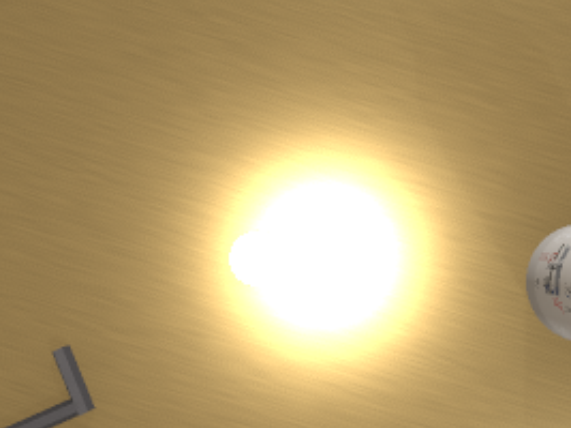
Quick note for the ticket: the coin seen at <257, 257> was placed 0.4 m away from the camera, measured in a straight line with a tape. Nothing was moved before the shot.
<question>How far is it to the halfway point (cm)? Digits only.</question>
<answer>20</answer>
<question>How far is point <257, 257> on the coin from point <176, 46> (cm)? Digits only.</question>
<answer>12</answer>
